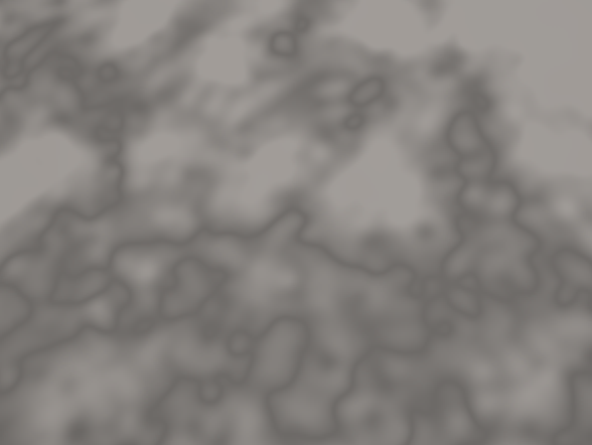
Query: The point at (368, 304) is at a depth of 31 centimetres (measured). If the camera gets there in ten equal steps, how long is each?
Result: 3.1 centimetres
